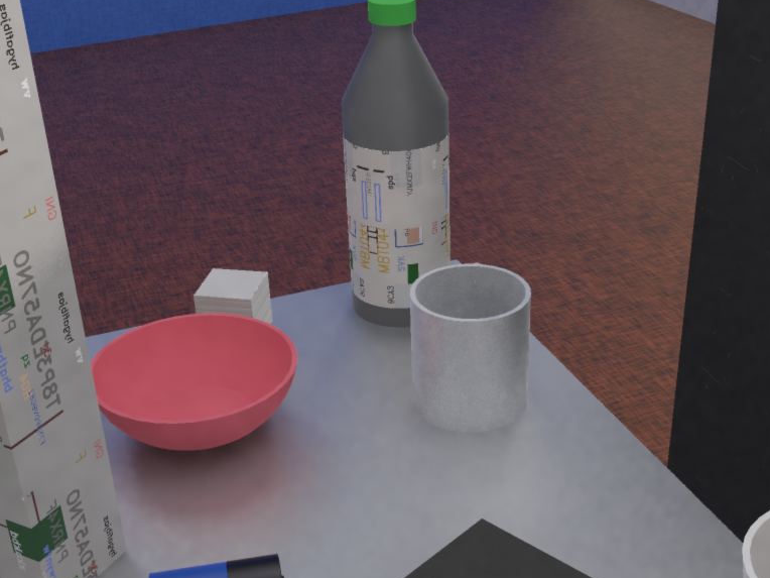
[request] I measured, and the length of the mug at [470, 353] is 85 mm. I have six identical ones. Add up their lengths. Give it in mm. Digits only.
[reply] 510
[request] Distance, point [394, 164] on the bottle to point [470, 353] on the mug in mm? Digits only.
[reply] 122
